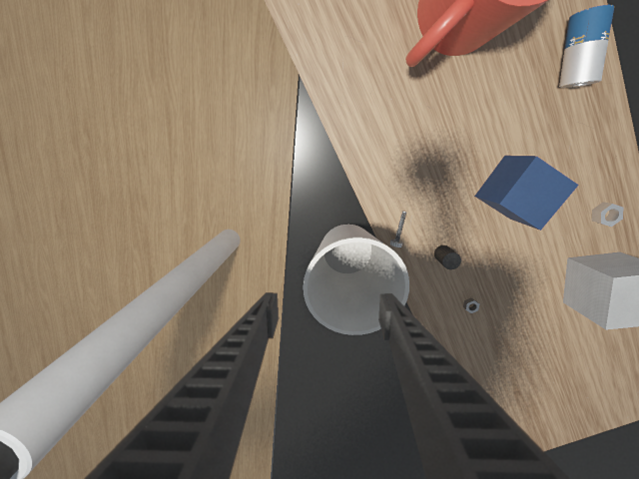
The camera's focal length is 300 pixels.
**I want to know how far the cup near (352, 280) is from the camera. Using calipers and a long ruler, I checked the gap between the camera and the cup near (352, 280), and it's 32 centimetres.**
The camera is 32 centimetres from the cup near (352, 280).

